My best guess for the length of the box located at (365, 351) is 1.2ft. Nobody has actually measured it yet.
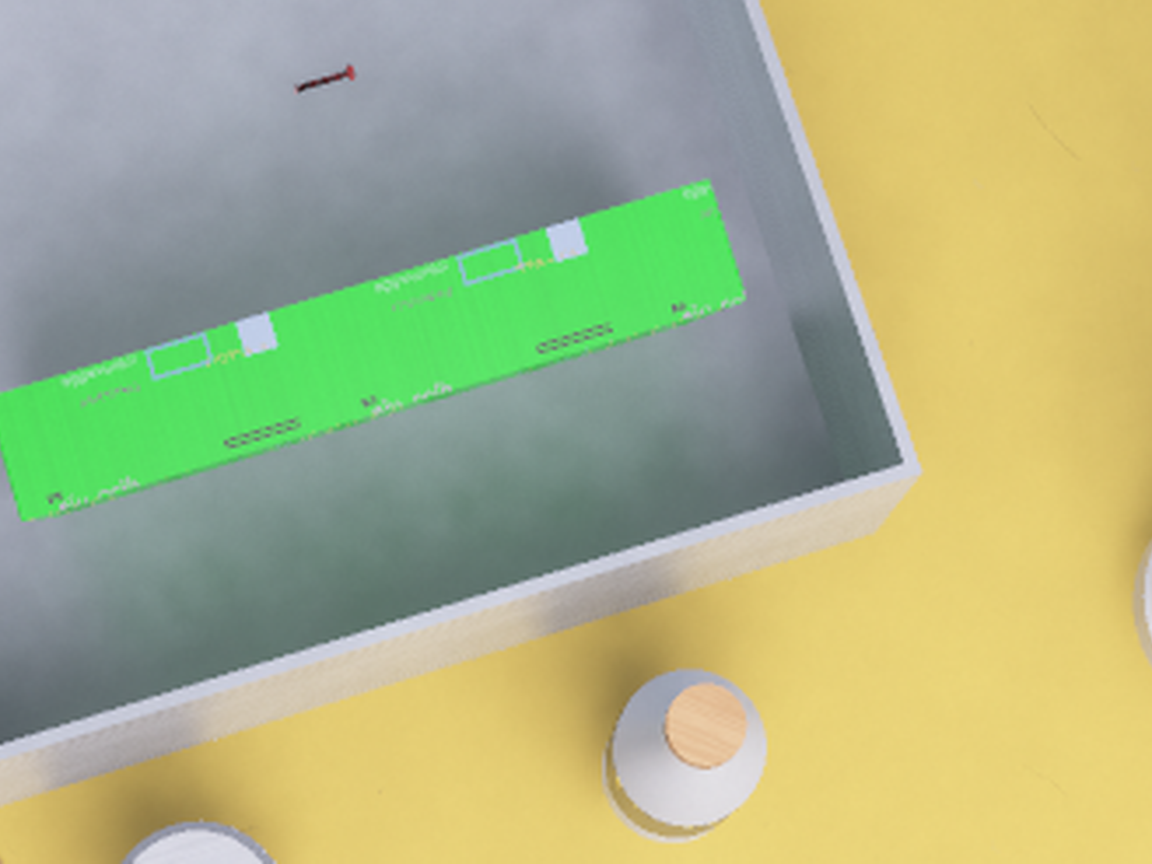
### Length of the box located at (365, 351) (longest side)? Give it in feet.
1

